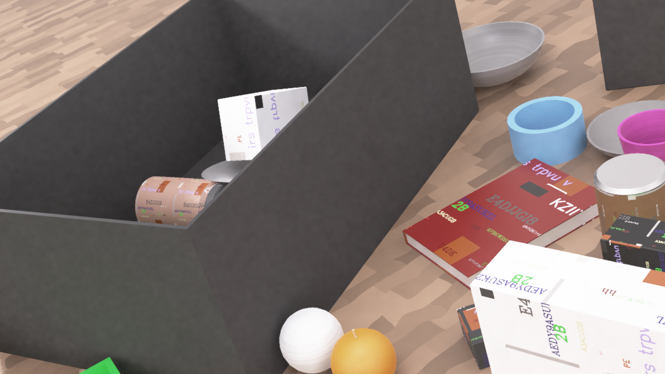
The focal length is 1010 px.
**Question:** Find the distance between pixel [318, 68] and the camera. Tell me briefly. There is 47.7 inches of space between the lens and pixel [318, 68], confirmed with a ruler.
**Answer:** Depth: 47.7 inches.

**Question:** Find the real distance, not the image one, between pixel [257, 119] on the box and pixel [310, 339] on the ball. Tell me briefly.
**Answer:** 12.7 inches

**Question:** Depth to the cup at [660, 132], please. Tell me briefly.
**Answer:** The camera is 35.8 inches from the cup at [660, 132].

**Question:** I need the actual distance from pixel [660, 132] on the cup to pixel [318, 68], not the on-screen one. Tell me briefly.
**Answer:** 17.5 inches

